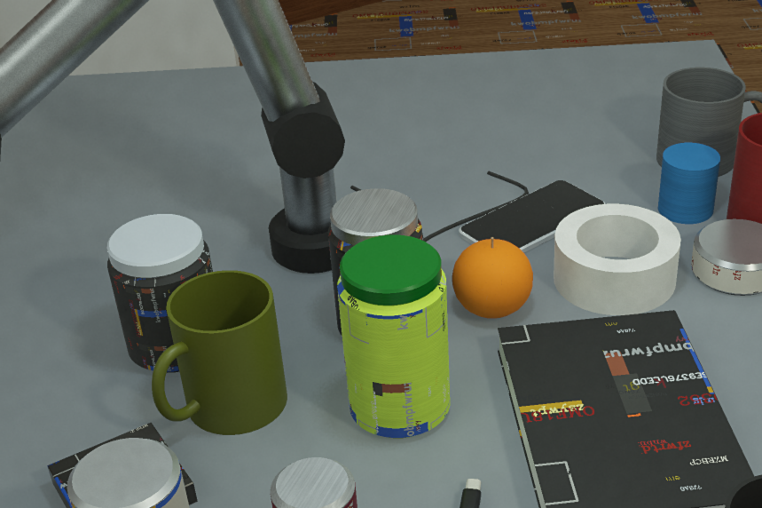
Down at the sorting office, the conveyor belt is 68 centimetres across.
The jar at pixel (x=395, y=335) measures 8 centimetres across.
